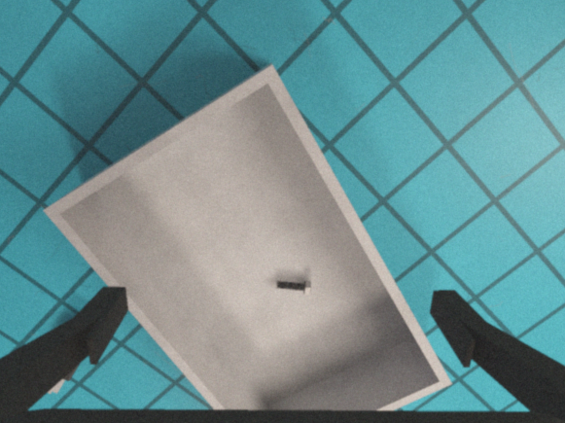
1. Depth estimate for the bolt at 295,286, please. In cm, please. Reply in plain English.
It's about 24.2 cm away.
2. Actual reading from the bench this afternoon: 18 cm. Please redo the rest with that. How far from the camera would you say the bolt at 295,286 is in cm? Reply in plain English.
Depth: 18 cm.
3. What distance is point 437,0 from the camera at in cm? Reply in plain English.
The depth is 15 cm.
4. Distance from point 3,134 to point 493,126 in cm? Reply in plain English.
Straight line: 18.8 cm.
